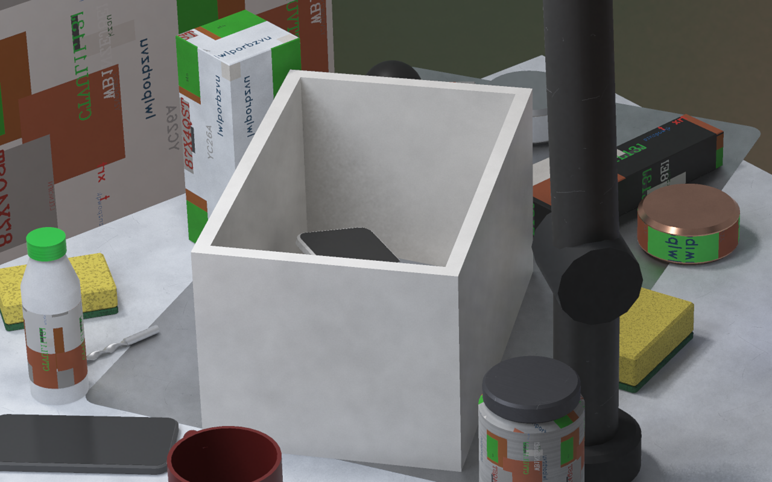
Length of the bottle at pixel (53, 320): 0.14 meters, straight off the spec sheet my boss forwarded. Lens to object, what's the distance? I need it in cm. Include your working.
Real span ≈ 14.0 cm (given)
Endpoints: (44, 227), (61, 404)
Span in the image = √((61 - 44)² + (404 - 227)²) = 178 px
Focal length ≈ 3190 px
Distance = focal length × real span / span in the image = 3190 × 14.0 / 178 = 250.9 cm
